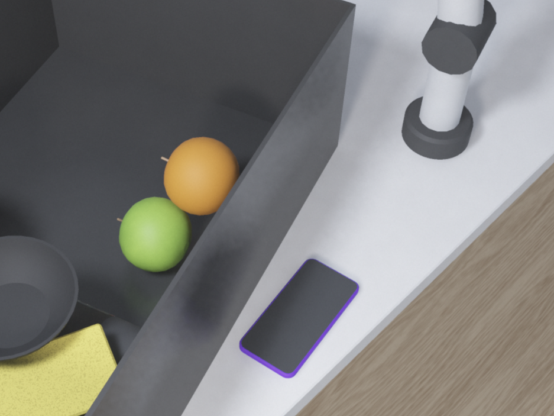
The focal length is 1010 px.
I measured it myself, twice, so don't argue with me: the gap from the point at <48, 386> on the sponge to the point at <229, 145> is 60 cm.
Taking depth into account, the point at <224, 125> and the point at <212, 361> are 46 cm apart.
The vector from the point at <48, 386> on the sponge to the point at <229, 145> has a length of 60 cm.
